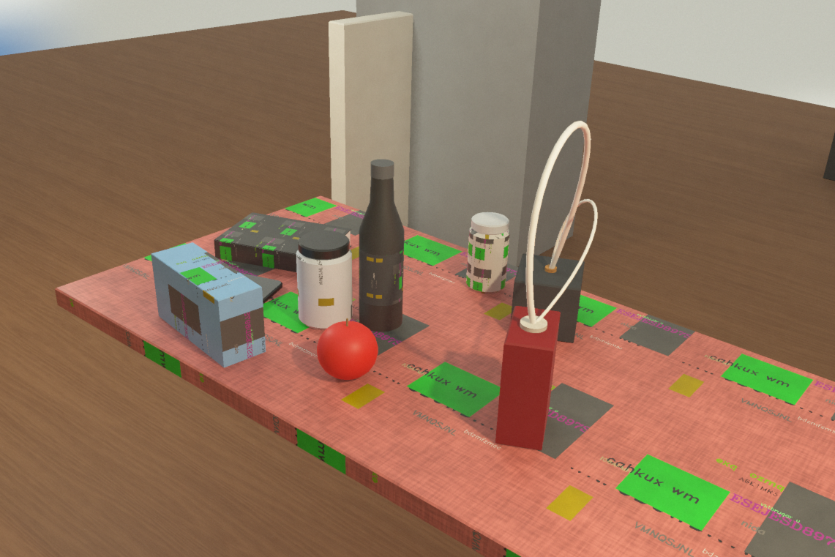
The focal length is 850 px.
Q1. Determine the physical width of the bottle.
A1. About 5.8 centimeters.

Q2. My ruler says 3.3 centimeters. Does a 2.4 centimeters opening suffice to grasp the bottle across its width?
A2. No.

